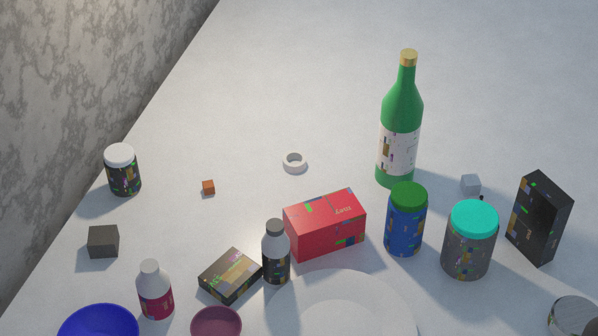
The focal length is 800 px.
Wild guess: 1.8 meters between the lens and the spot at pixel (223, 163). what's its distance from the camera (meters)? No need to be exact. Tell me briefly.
The camera is 1.6 meters from the spot at pixel (223, 163).

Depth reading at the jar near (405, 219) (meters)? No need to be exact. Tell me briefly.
Roughly 1.4 meters from the viewpoint.

